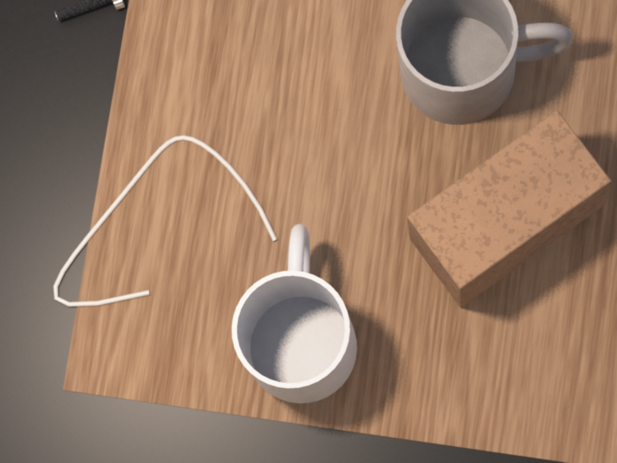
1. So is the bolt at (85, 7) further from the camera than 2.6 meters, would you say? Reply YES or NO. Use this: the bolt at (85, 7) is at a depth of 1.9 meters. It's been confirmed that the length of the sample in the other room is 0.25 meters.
NO.
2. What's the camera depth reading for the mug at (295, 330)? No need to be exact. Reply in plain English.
The distance from the camera to the mug at (295, 330) is 1.8 meters.
